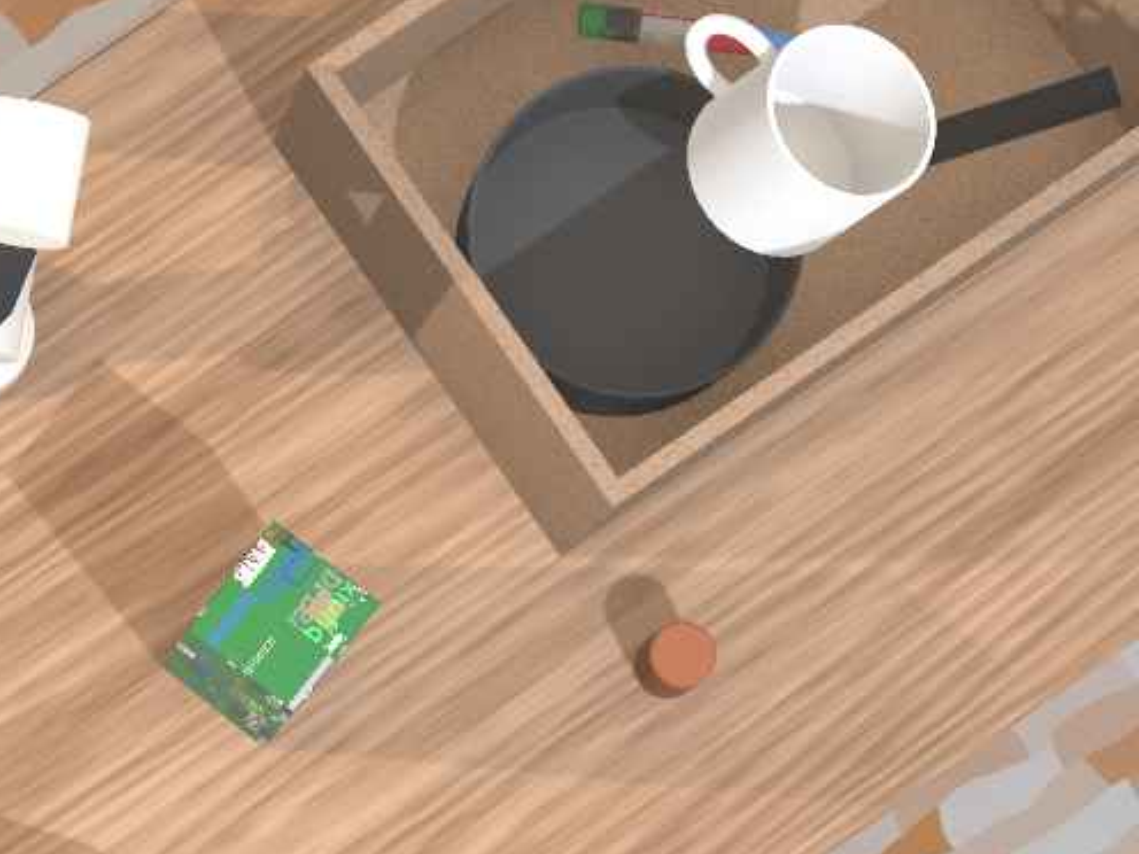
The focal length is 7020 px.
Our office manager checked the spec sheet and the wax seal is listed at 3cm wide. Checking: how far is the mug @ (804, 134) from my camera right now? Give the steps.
Actual size ≈ 12.0 cm
Endpoints: (690, 135), (933, 135)
Size in the image = 933 - 690 = 243 px
Depth = focal length · actual size / size in the image = 7020 · 12.0 / 243 = 346.7 cm
